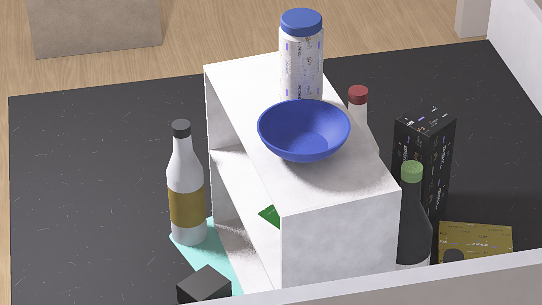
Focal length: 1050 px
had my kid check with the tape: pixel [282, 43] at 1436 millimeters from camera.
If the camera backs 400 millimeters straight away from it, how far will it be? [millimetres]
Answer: Going by the figure you gave, it's 1836 millimeters.
